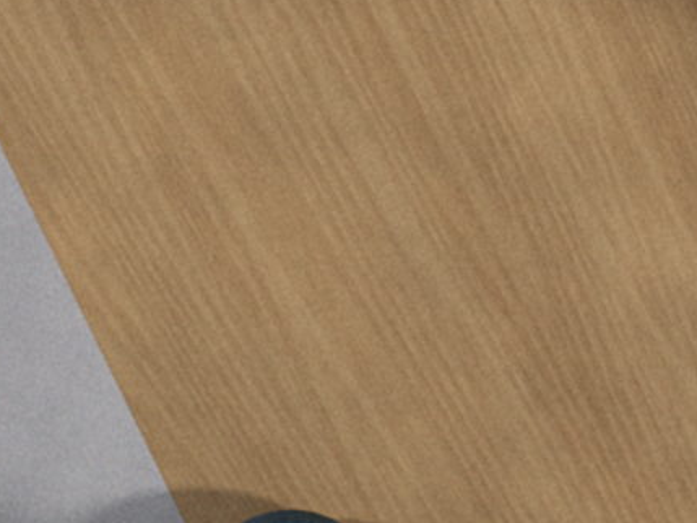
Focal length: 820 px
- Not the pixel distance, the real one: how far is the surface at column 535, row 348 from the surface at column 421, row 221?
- 5 cm
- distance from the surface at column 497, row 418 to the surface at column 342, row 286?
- 6.1 cm
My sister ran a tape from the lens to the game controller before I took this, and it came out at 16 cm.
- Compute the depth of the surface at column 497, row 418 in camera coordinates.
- 24.3 cm
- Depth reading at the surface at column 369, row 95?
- 22.5 cm
